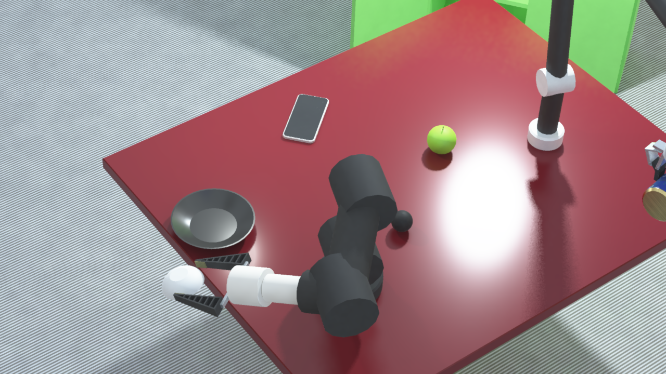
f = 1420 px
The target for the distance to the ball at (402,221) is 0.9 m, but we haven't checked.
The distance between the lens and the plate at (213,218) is 2.8 m.
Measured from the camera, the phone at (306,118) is 3 m away.
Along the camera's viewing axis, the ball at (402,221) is 2.8 m out.
